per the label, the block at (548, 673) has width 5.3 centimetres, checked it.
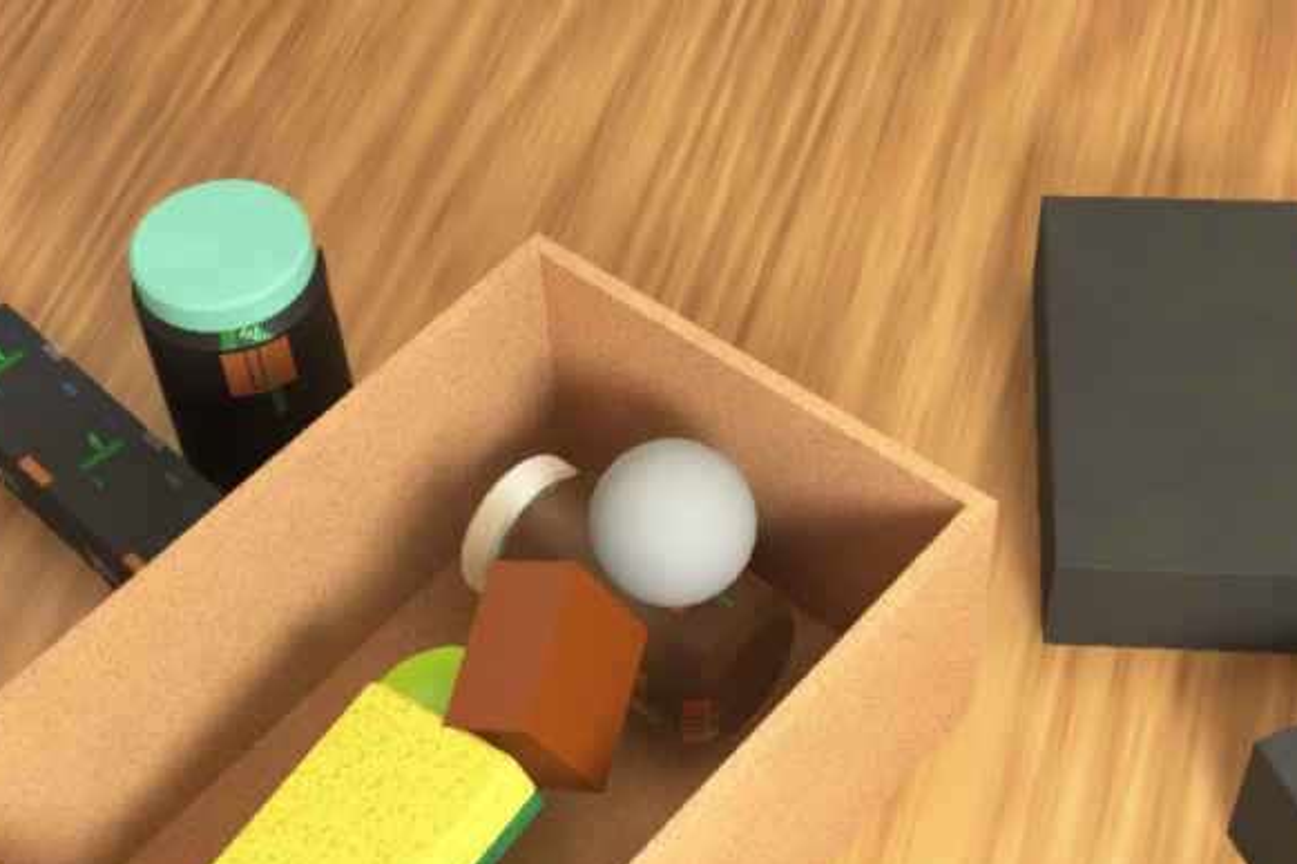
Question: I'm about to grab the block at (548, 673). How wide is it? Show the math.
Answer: True size ≈ 5.3 cm (given)
So the width is 5.3 cm.
